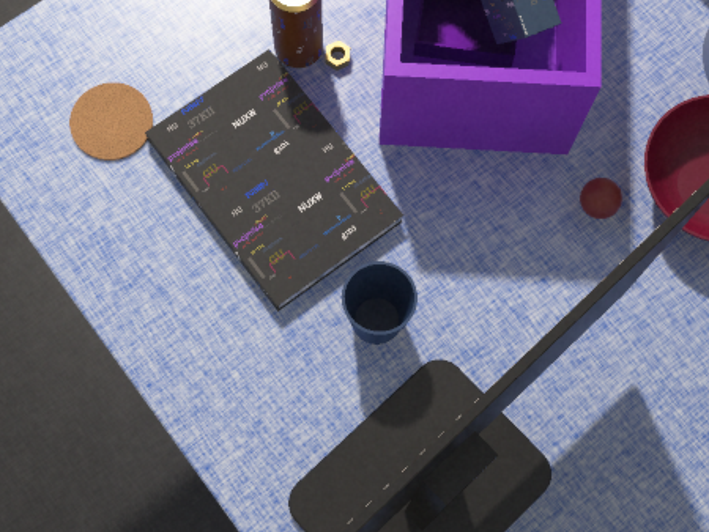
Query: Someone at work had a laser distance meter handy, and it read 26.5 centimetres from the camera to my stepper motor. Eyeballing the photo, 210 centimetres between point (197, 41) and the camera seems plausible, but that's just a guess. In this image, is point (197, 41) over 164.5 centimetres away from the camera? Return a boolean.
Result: false
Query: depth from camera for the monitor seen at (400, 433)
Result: approximately 118.4 centimetres
